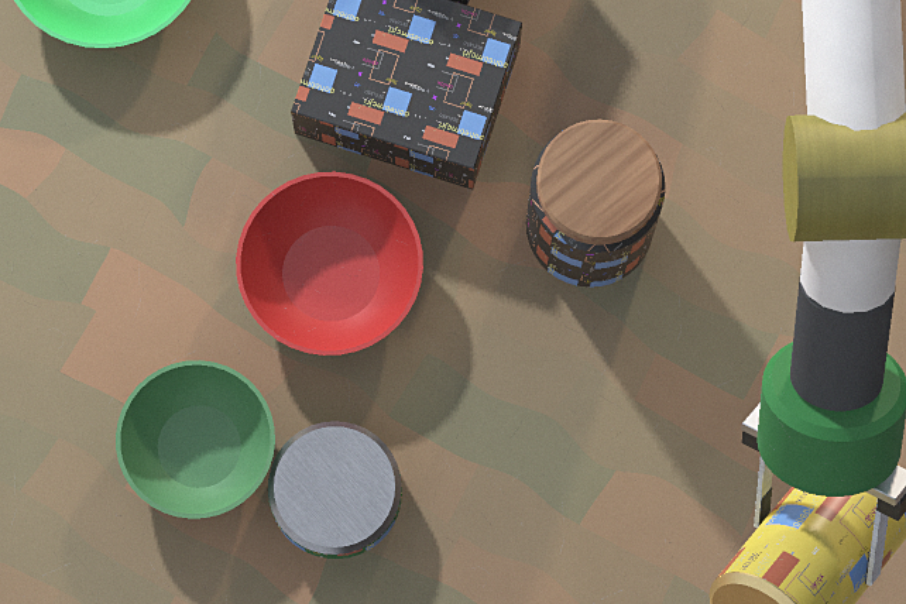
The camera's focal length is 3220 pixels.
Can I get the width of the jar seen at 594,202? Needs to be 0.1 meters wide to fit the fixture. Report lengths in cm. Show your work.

Distance from the camera: about 197.4 cm
Edge pixels: (529, 194), (659, 211)
Span in the image = sqrt((659 - 529)^2 + (211 - 194)^2) = 131 px
Actual span = distance from the camera * span in the image / focal length = 197.4 * 131 / 3220 = 8.0 cm
